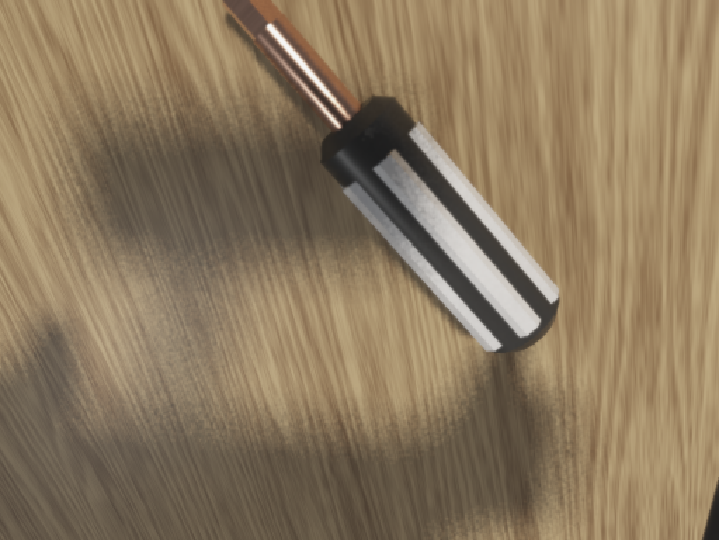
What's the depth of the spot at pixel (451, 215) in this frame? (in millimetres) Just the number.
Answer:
140
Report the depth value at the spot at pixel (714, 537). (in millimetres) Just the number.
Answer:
88
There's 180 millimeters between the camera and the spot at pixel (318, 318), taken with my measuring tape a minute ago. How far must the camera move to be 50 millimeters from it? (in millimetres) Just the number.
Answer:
130
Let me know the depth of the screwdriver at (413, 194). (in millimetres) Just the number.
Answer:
133
